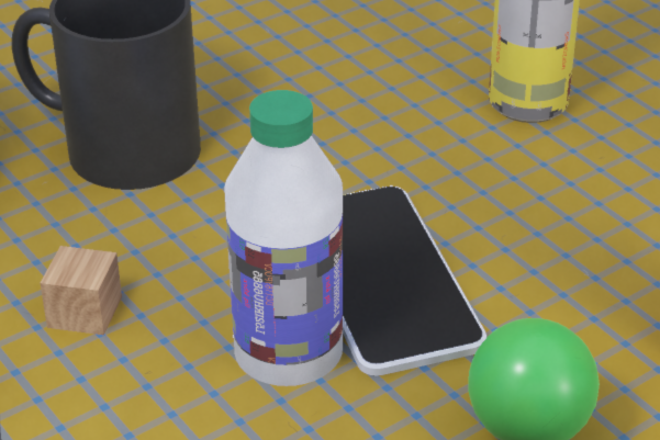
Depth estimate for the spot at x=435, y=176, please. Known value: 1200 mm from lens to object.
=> 1200 mm.
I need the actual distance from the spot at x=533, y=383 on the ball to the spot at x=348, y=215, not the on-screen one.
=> Approximately 272 mm.
